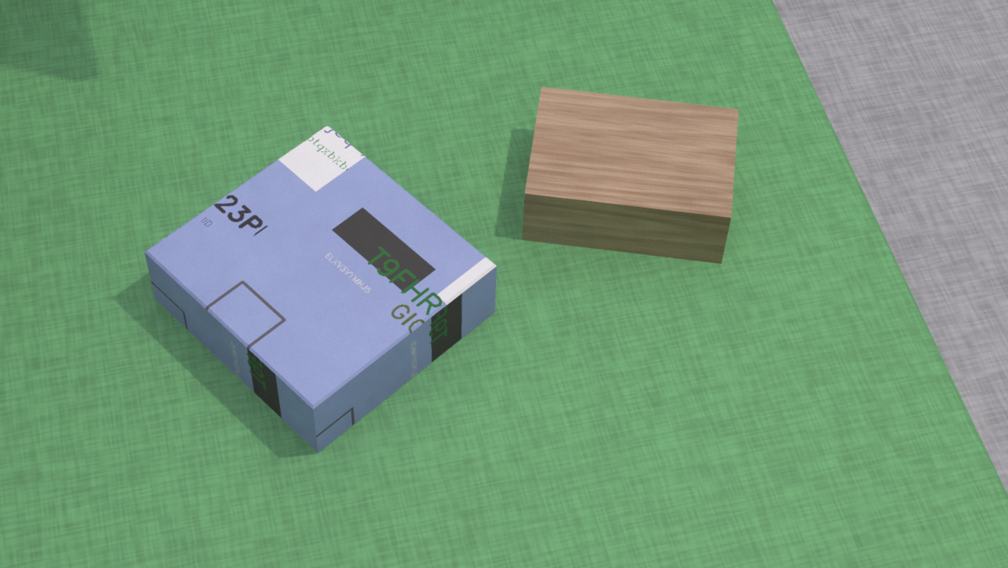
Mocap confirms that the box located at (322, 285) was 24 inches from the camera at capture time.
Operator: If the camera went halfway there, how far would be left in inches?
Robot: 12 inches
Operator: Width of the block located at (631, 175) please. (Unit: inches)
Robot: 2.9 inches
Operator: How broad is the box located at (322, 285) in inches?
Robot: 3.5 inches
